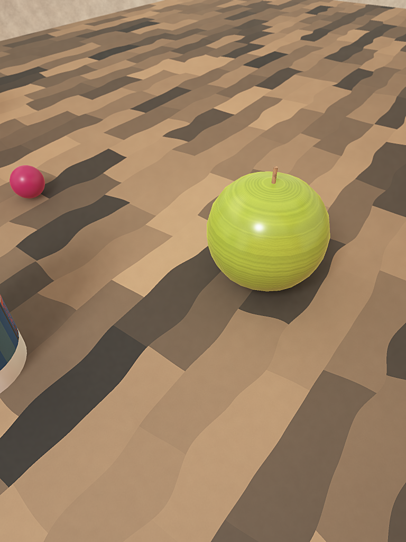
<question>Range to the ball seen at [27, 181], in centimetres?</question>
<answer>34 cm</answer>
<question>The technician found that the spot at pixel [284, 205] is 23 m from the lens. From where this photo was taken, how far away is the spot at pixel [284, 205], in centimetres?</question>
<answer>I think there's been a mix-up: it looks like 23 cm, not 23 m.</answer>
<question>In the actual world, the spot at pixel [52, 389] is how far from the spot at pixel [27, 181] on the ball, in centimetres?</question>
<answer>20 cm</answer>
